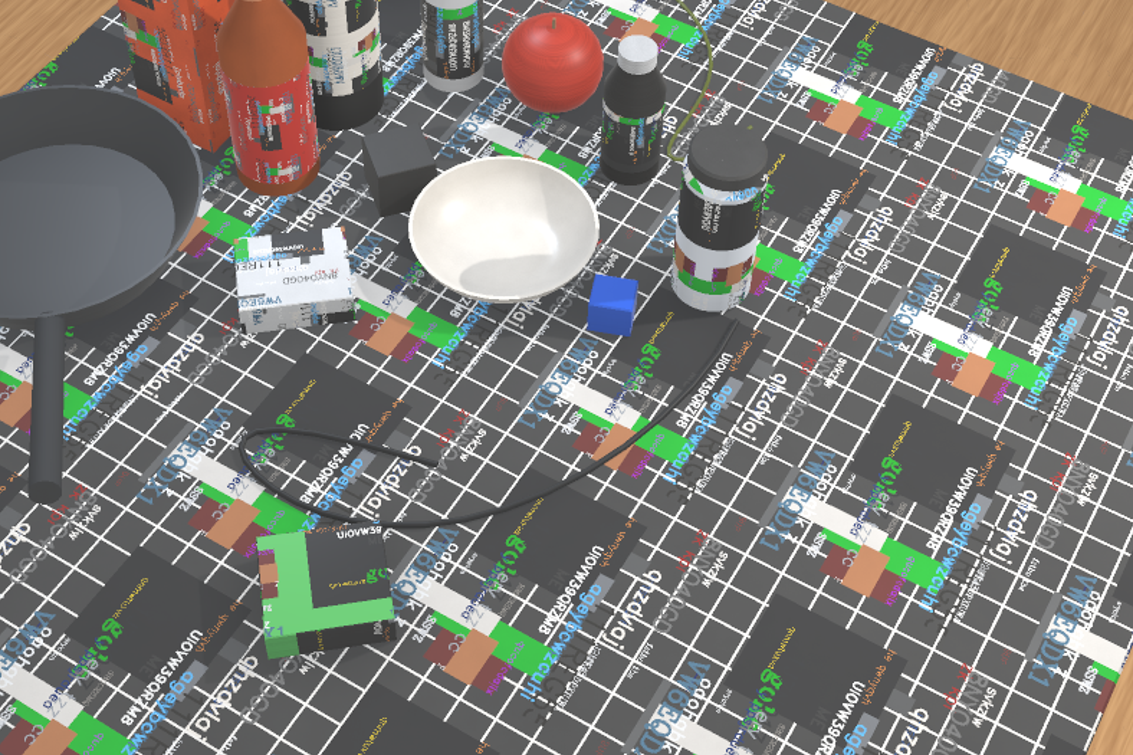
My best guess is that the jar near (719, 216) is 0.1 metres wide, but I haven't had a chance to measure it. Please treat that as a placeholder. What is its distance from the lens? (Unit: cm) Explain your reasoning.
Physical span ≈ 5.8 cm
Edges: (678, 211), (759, 223)
Span in pixels = sqrt((759 - 678)^2 + (223 - 211)^2) = 82 px
Focal length ≈ 1820 px
Depth = focal length * physical span / span in pixels = 1820 * 5.8 / 82 = 128.7 cm
